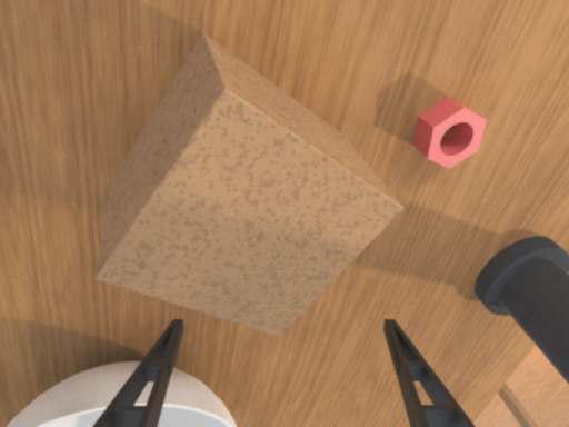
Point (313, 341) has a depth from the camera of 39.9 centimeters.
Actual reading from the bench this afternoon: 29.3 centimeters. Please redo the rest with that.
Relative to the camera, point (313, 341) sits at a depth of 29.3 centimeters.
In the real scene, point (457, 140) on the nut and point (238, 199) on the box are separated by 13.6 centimeters, point to point.
